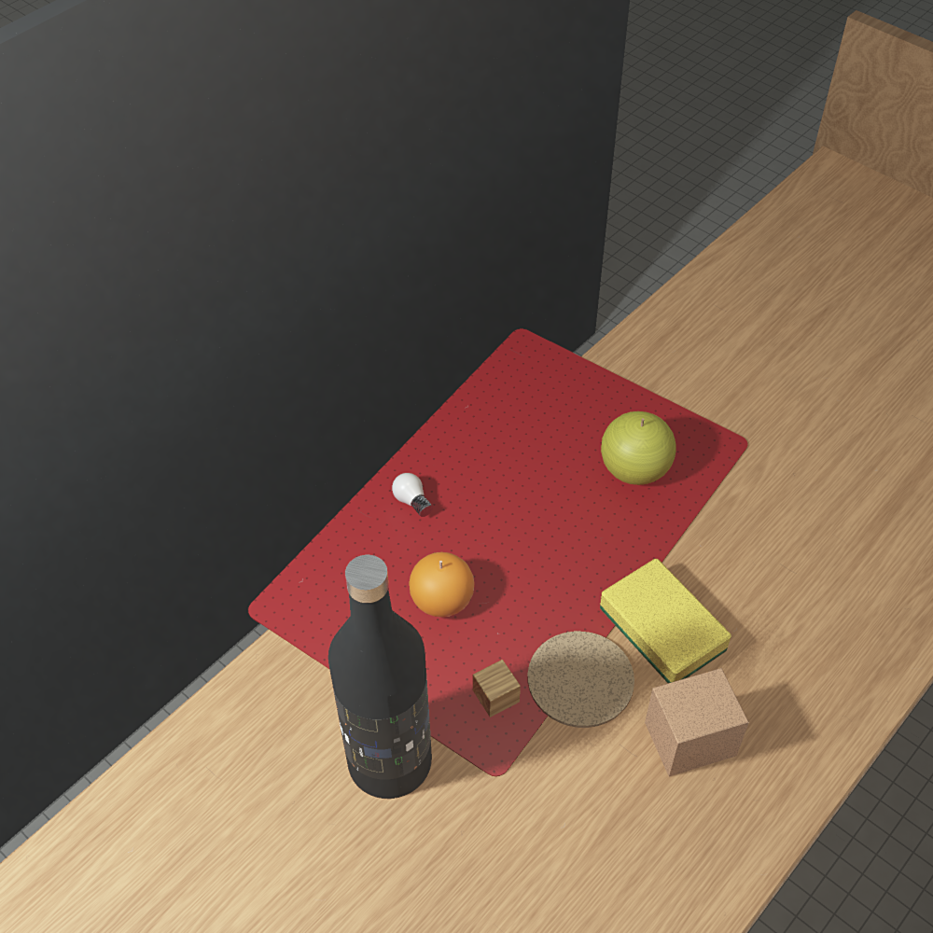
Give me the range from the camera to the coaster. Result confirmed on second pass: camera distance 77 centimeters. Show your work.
Distance = 77.0 cm (given)
Answer: 77.0 cm
